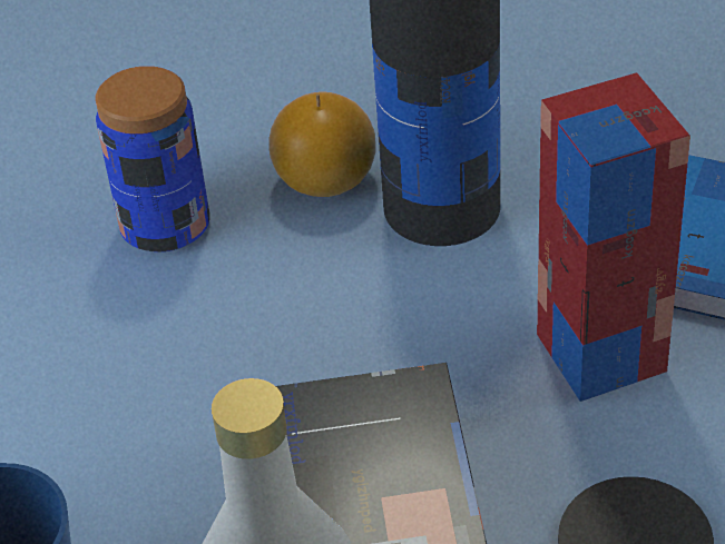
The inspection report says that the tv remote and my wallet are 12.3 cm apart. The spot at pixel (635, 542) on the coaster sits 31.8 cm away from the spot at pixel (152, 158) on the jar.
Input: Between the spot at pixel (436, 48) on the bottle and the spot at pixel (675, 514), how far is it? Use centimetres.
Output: 25.4 cm
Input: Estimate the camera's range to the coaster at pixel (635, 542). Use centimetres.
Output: 74.4 cm
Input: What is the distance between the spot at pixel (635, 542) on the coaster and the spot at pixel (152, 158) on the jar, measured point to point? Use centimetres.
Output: 31.8 cm
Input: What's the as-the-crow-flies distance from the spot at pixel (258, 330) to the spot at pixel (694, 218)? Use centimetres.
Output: 24.3 cm
